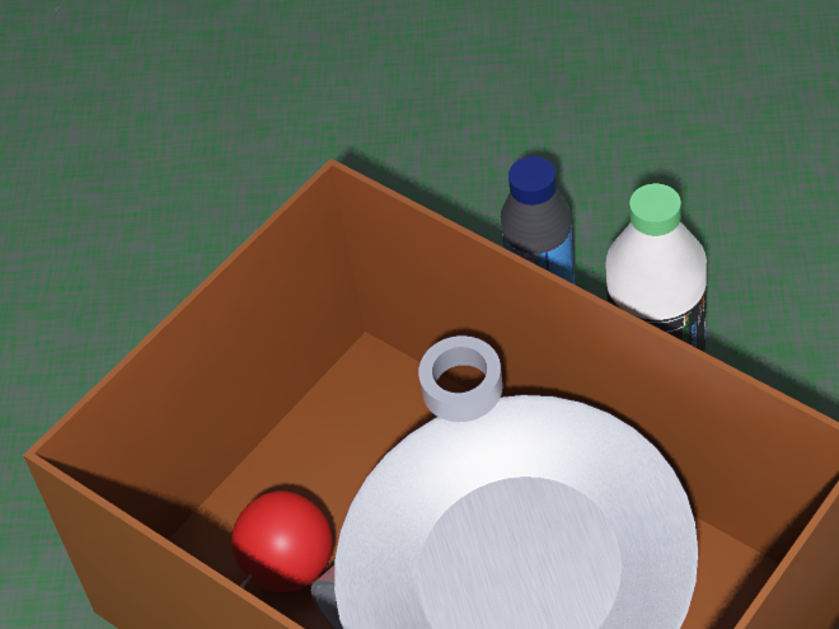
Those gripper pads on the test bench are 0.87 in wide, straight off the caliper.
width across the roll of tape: 1.9 in
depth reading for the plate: 42.8 in
